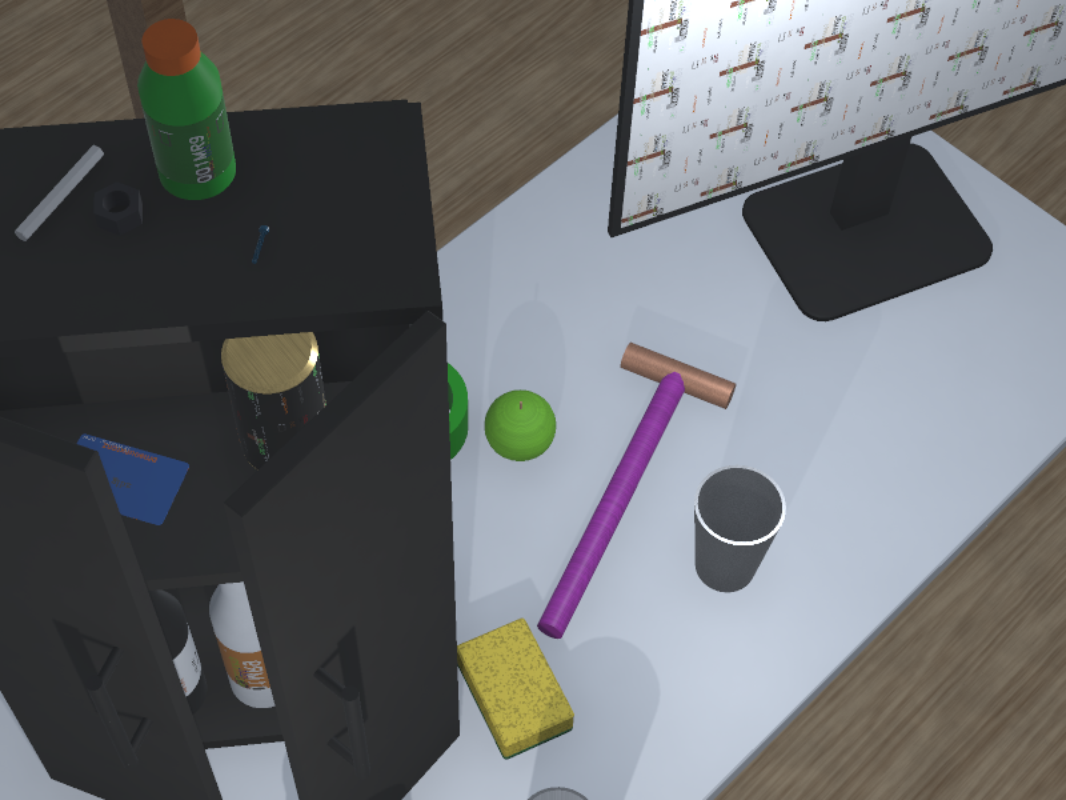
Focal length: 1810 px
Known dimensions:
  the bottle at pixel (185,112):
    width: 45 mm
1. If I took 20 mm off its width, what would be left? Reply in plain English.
It works out to 25 mm.
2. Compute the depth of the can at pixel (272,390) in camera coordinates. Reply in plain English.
Relative to the camera, the can at pixel (272,390) sits at a depth of 1236 mm.
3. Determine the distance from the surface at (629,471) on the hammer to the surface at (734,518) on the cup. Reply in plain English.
In the real scene, the surface at (629,471) on the hammer and the surface at (734,518) on the cup are separated by 110 mm, point to point.
